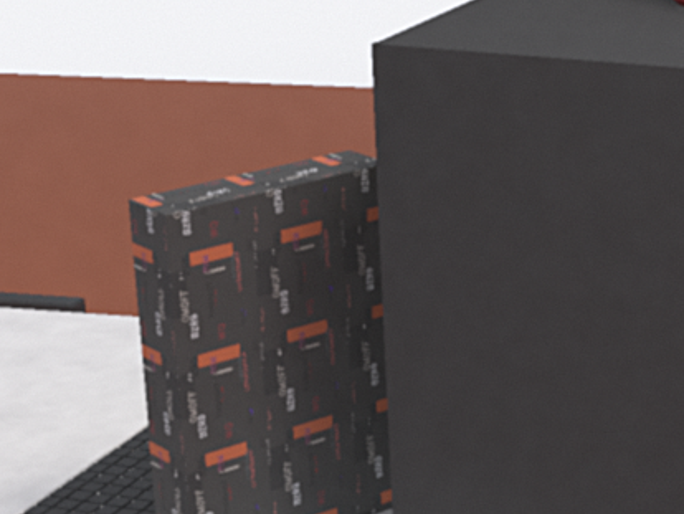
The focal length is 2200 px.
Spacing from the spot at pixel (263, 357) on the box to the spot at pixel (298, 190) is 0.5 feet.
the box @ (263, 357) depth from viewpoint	6.5 feet
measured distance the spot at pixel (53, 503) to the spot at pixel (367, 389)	1.1 feet
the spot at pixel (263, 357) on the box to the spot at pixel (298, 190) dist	0.5 feet
